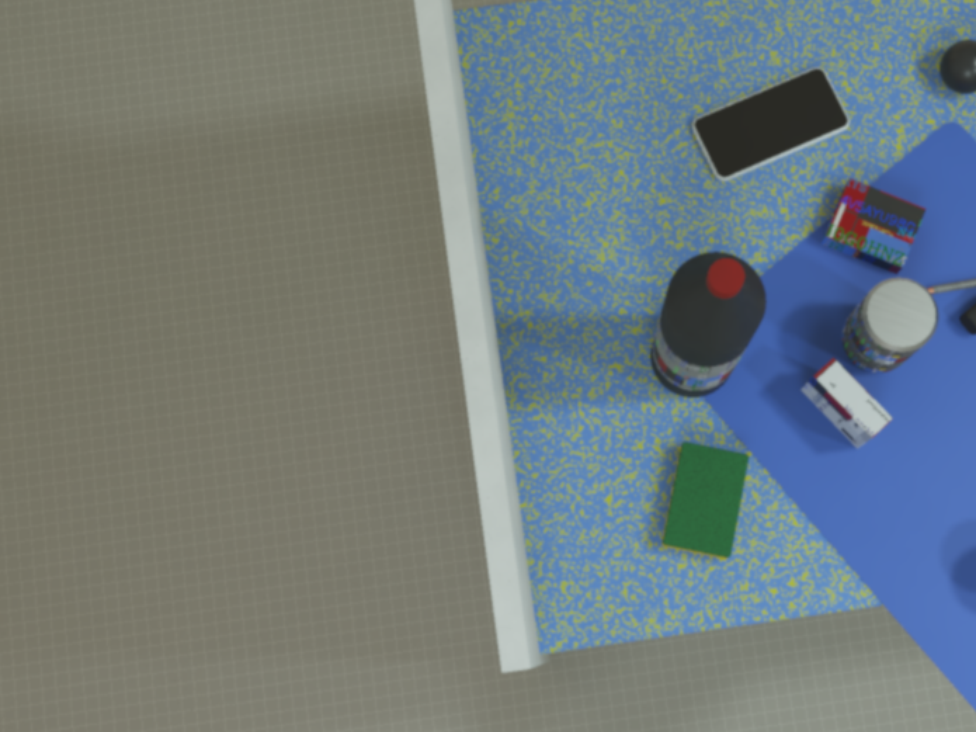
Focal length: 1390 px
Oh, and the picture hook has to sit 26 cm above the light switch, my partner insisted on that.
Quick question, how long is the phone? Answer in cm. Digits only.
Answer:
16
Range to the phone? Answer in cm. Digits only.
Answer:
149
